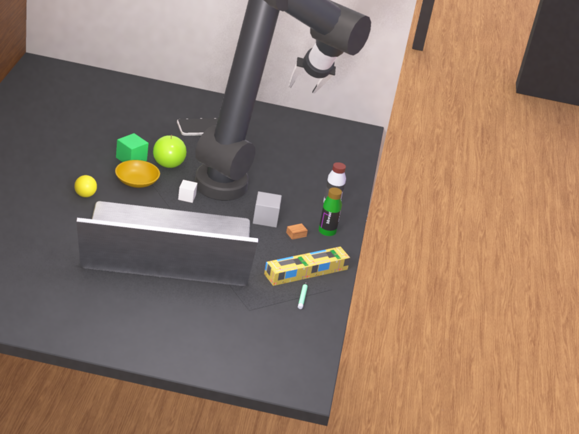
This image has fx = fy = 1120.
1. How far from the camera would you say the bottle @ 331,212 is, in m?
2.57 metres.
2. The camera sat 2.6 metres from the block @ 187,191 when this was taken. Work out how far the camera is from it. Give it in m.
2.6 metres.
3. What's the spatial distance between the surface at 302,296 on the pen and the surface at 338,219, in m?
0.27 metres.
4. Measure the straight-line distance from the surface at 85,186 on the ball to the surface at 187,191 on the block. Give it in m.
0.23 metres.
